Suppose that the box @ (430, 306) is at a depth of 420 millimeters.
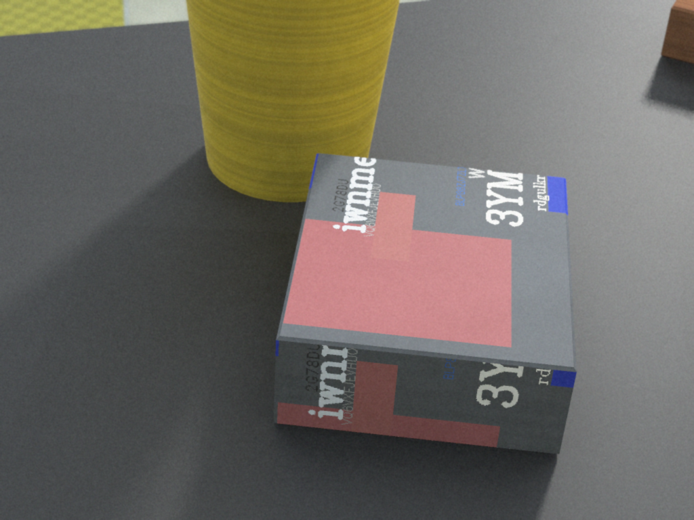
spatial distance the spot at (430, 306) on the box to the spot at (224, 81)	131 millimeters.
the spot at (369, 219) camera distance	456 millimeters.
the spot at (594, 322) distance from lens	476 millimeters.
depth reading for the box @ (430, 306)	420 millimeters.
